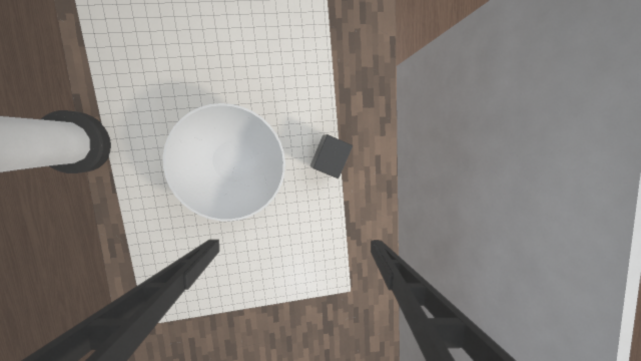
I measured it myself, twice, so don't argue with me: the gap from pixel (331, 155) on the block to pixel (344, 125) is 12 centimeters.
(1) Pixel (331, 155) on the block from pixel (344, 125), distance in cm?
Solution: 12 cm
